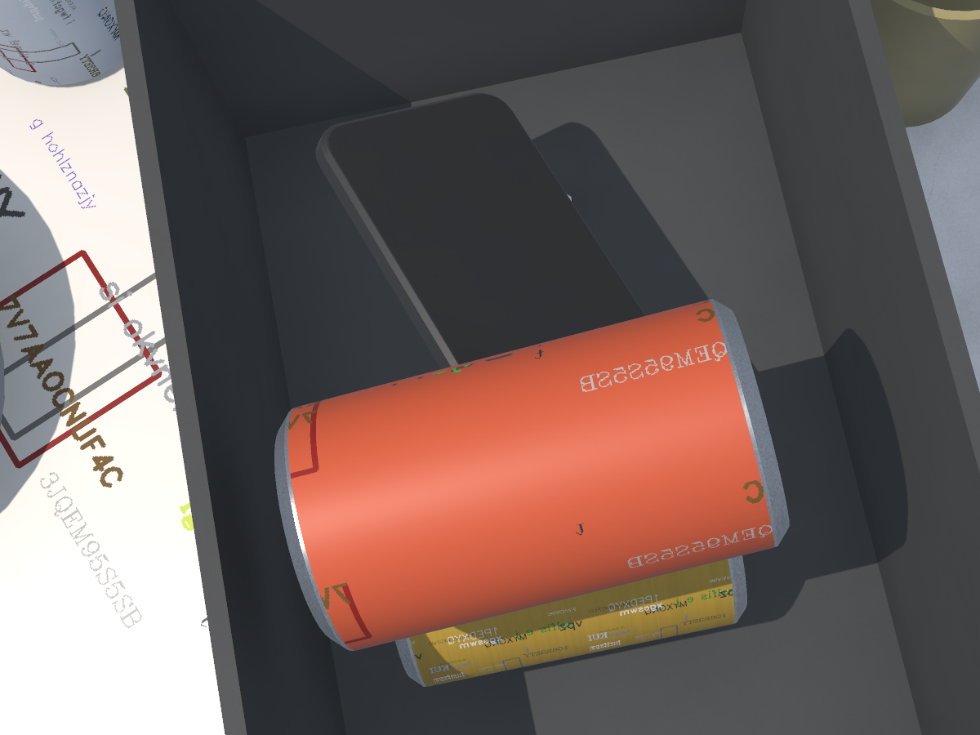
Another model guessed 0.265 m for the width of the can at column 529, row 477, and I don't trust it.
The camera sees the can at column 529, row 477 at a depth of 0.413 m.
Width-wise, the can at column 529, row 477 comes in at 0.064 m.
